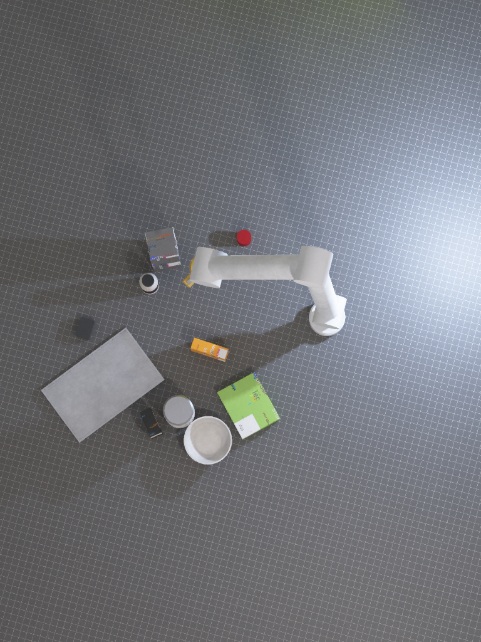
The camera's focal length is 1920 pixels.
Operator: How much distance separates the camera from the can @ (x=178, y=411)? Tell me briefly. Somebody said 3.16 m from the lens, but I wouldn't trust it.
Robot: 4.61 m, roughly.
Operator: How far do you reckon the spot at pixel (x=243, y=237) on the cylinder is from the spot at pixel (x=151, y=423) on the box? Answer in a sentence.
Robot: It comes to 0.51 m.
